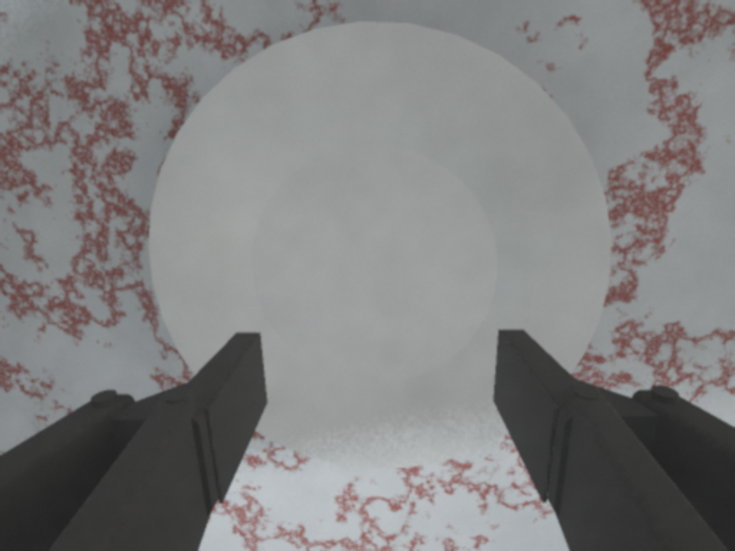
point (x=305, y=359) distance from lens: 225 mm
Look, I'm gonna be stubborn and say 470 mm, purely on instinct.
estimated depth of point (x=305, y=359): 225 mm
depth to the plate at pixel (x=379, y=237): 201 mm
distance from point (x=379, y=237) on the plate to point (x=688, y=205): 145 mm
